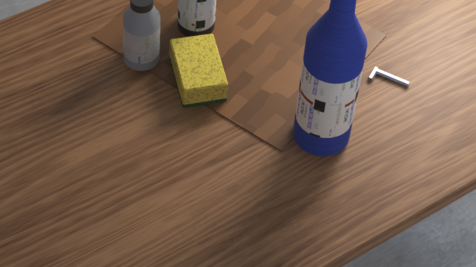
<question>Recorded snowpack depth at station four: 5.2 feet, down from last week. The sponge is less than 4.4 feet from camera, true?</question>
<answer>No</answer>
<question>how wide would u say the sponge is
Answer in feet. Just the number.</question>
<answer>0.2</answer>
